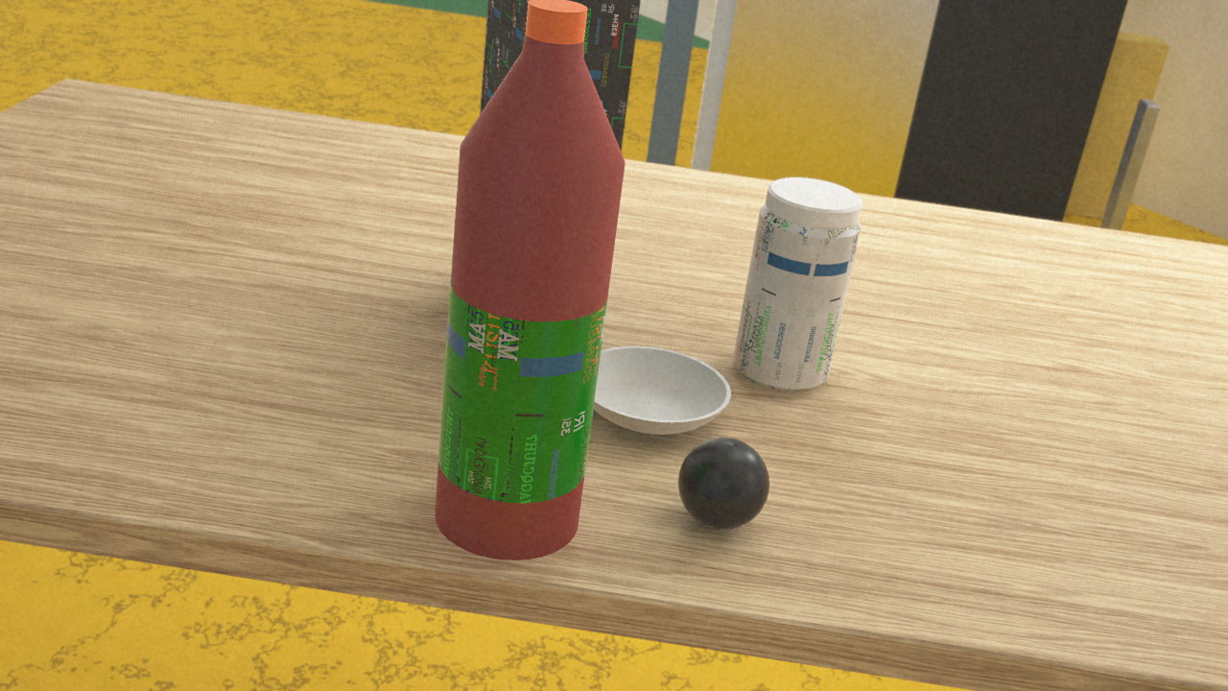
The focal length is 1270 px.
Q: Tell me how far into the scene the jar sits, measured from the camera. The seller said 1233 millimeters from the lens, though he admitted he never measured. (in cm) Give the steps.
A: Physical size ~ 16.1 cm
Edge pixels: (776, 390), (818, 179)
Size in pixels = sqrt((818 - 776)**2 + (390 - 179)**2) = 215 px
Distance = focal length * physical size / size in pixels = 1270 * 16.1 / 215 = 95.1 cm
